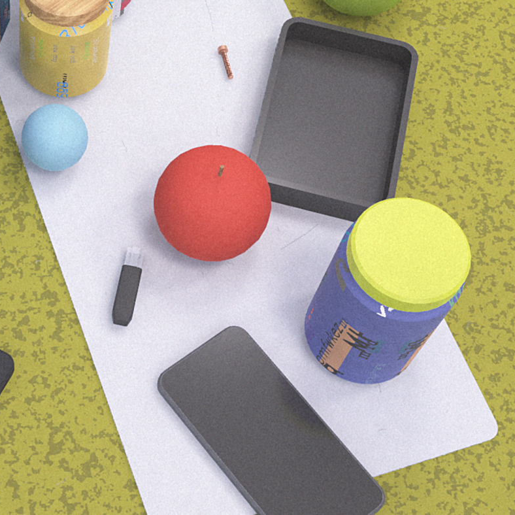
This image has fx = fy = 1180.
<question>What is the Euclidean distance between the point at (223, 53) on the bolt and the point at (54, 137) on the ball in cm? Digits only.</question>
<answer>16.6</answer>
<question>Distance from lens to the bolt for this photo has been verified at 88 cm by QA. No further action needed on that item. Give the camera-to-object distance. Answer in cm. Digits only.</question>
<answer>88</answer>
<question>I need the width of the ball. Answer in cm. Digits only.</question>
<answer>4.5</answer>
